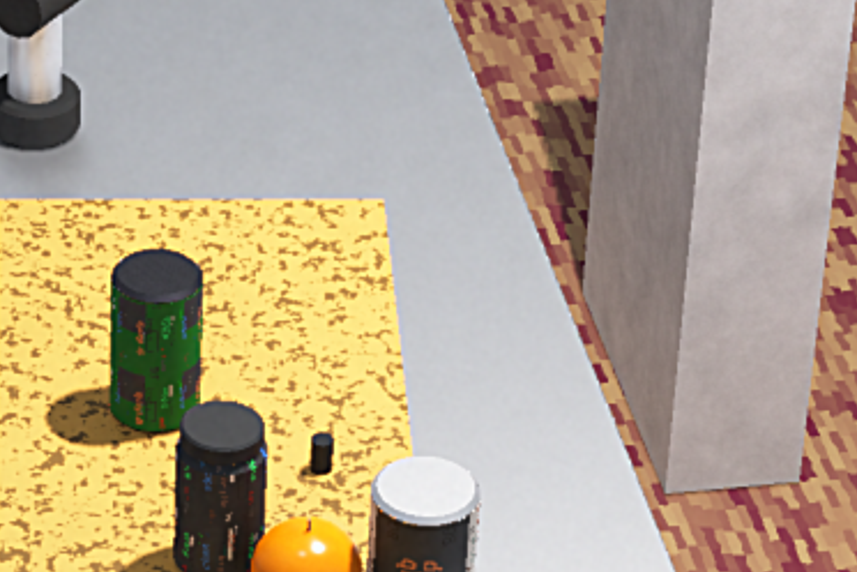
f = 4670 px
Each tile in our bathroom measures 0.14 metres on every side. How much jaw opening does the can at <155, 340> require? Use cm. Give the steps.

Depth ≈ 332.0 cm
Edge pixels: (112, 340), (202, 342)
Size in pixels = √((202 - 112)² + (342 - 340)²) = 90 px
Real size = depth · size in pixels / focal length = 332.0 · 90 / 4670 = 6.4 cm
